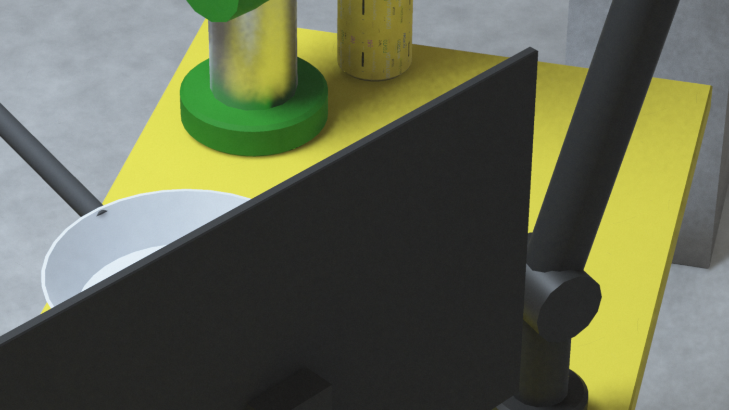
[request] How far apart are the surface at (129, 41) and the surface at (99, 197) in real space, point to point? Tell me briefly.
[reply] Somewhere around 0.41 m.
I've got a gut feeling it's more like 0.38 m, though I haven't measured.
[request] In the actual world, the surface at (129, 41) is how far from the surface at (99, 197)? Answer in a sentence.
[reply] It comes to 0.41 m.
